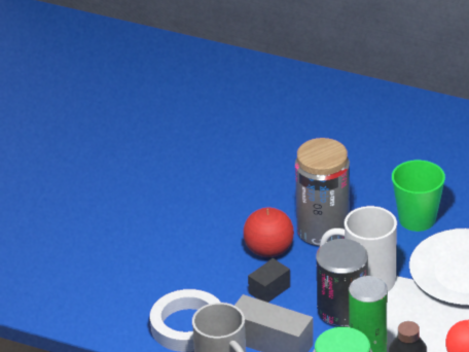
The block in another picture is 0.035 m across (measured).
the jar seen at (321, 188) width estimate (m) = 0.08
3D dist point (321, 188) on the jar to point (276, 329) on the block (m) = 0.25
